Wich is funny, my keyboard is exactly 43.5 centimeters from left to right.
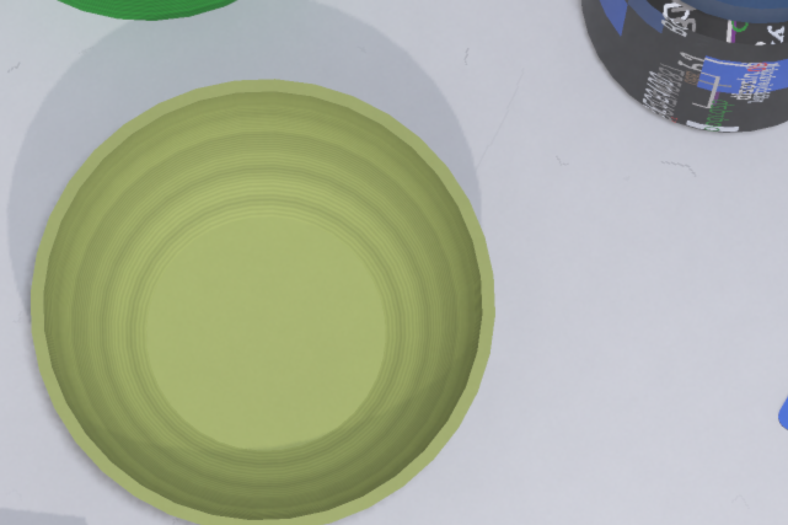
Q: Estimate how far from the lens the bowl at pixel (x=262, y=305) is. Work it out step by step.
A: Actual span ≈ 10.7 cm
Opposite edges: (47, 391), (477, 220)
Span in pixels = √((477 − 47)² + (391 − 220)²) = 463 px
Focal length ≈ 4200 px
Depth = focal length × actual span ÷ span in pixels = 4200 × 10.7 ÷ 463 = 97.1 cm
